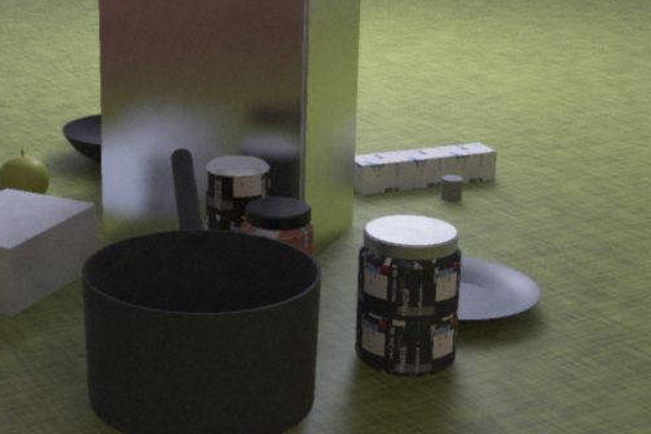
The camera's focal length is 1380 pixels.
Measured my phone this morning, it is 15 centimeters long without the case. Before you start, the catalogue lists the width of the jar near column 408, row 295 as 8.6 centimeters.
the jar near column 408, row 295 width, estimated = 8.6 centimeters
